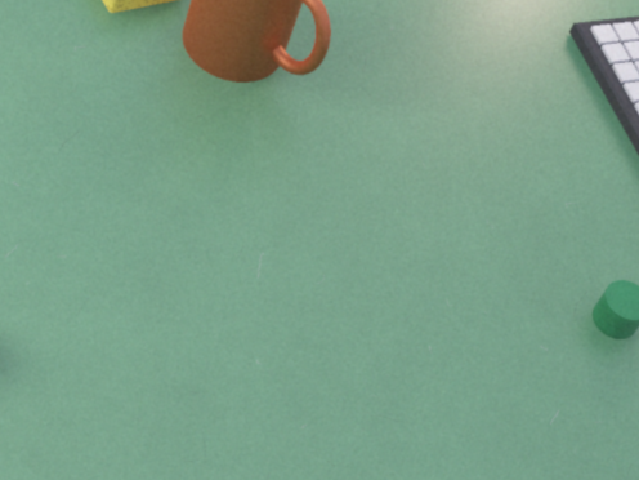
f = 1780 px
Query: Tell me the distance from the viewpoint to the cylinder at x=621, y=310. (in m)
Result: Depth: 1.167 m.
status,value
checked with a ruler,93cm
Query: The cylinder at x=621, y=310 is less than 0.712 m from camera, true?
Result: No.
